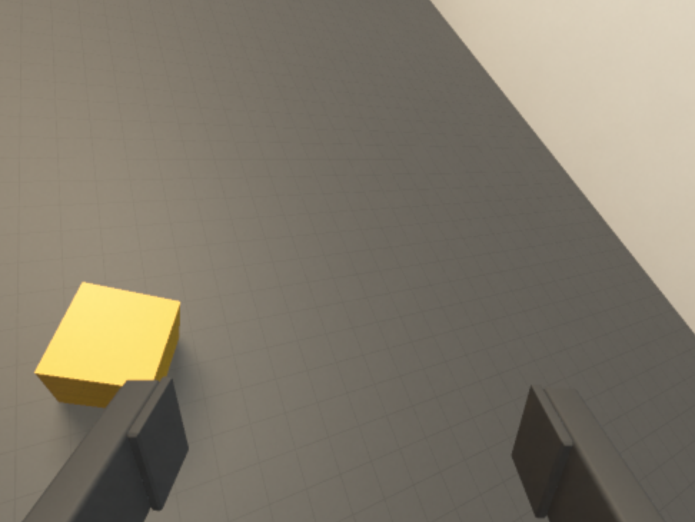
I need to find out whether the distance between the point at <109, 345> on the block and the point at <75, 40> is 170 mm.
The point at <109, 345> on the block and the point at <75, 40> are 279 mm apart.
